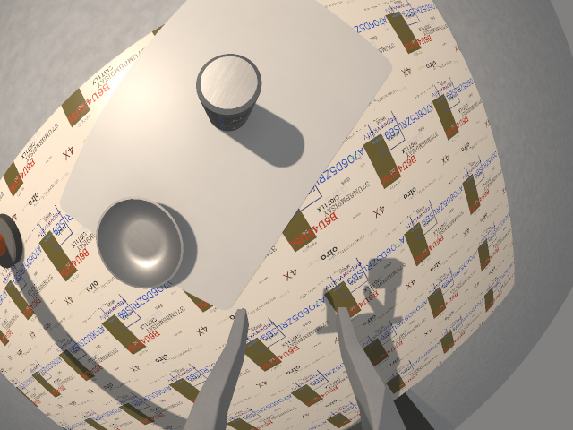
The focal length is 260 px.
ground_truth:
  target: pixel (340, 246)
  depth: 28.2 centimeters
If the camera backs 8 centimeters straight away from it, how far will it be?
That would be 36.2 centimeters.
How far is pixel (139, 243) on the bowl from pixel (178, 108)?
Straight line: 13.5 centimeters.
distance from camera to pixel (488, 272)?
Depth: 36.5 centimeters.
